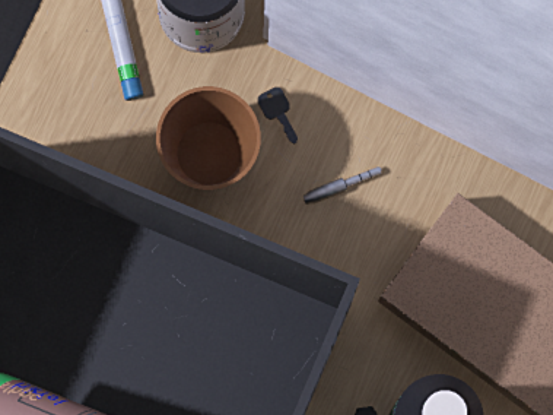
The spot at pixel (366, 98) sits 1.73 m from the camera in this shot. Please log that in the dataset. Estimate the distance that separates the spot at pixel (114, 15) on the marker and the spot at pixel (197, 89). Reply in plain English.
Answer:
From the spot at pixel (114, 15) on the marker to the spot at pixel (197, 89) it is 0.09 m.
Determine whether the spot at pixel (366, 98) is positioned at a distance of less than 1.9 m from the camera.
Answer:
yes
